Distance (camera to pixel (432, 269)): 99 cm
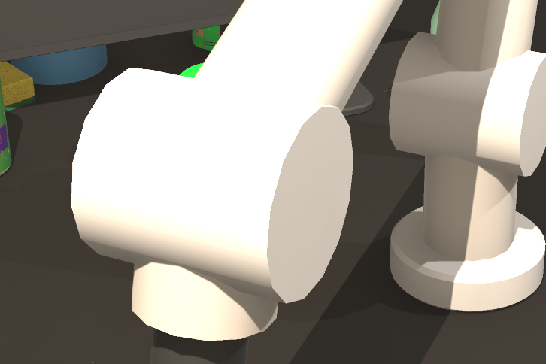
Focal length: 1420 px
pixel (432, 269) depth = 99 cm
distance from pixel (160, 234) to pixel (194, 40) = 82.1 cm
